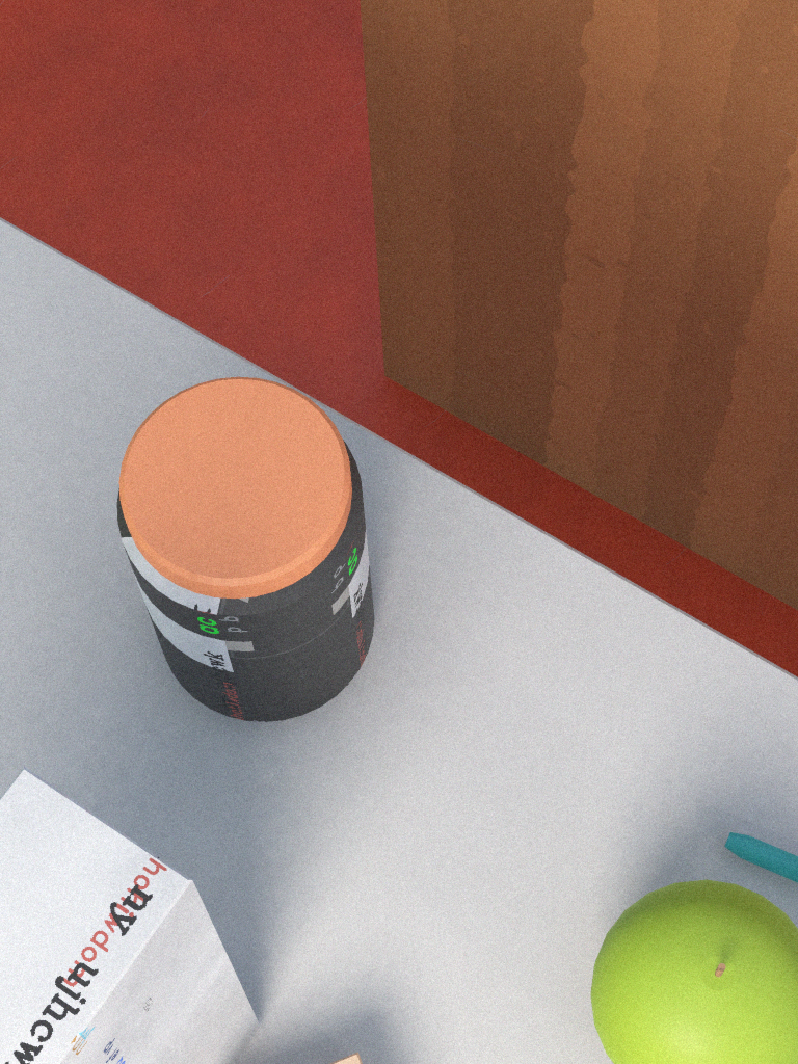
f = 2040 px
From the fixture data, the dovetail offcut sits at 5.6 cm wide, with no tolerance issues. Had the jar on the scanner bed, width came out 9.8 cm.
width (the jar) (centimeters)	9.8
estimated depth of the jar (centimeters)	80.9
